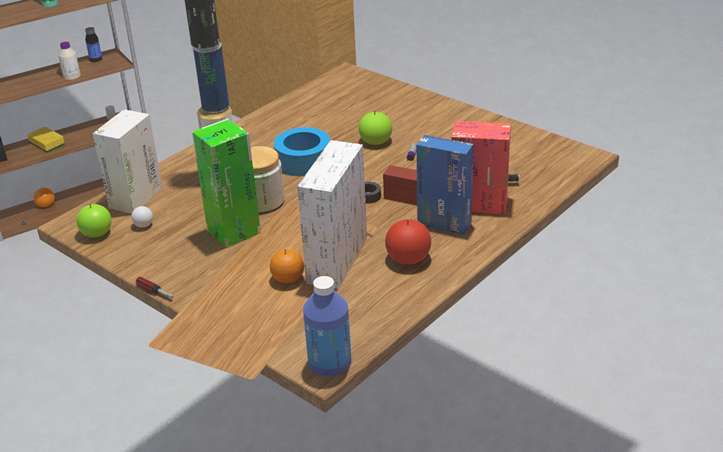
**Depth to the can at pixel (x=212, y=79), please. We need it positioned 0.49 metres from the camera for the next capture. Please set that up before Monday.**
The can at pixel (x=212, y=79) is at a depth of 1.89 metres.

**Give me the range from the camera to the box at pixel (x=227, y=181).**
The box at pixel (x=227, y=181) sits 1.77 metres from the camera.

